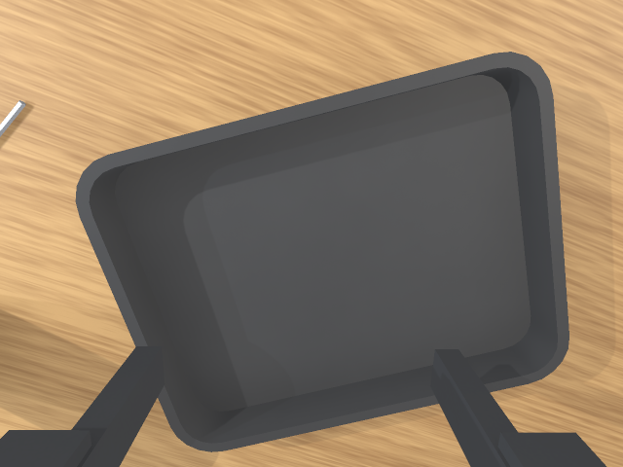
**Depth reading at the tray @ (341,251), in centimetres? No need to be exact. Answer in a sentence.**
The depth is 25 cm.

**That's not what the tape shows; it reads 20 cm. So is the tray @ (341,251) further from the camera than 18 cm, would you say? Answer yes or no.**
Yes

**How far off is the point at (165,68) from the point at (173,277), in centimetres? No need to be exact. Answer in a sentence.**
I get 10 cm.

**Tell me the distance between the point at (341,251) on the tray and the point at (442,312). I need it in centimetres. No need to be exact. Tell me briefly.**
7 cm

